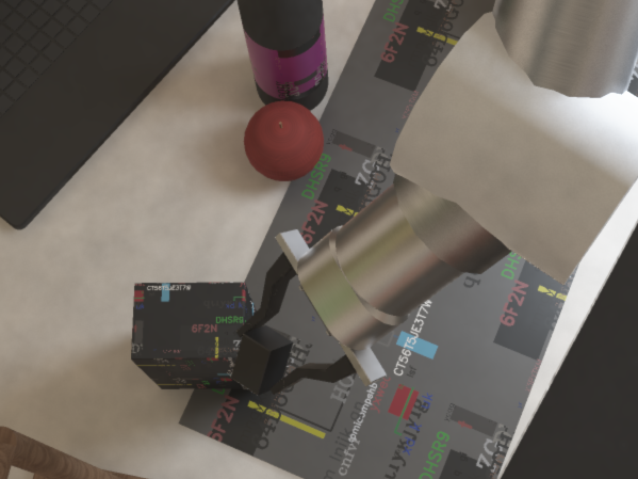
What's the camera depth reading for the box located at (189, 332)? 962mm.
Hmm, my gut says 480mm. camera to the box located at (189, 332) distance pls 962mm.
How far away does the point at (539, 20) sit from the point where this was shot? 601mm.
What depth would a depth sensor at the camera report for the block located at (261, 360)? 777mm.
